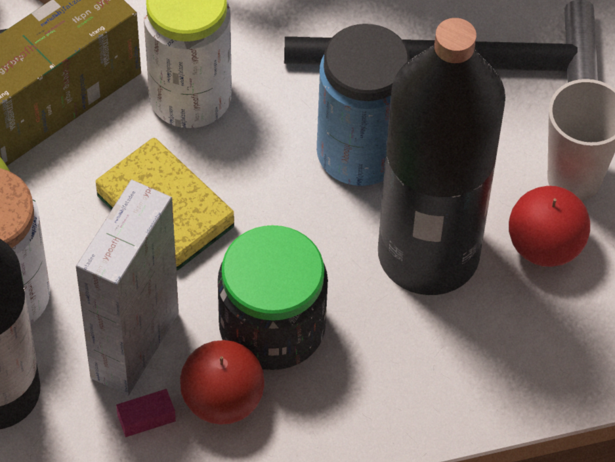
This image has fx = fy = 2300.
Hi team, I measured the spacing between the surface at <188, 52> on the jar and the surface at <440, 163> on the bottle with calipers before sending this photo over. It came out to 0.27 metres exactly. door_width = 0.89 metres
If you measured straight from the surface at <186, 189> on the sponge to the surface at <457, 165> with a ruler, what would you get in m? Straight-line distance, the surface at <186, 189> on the sponge to the surface at <457, 165>: 0.29 metres.
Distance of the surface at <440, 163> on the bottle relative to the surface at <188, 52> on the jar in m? Going straight from the surface at <188, 52> on the jar to the surface at <440, 163> on the bottle covers 0.27 metres.
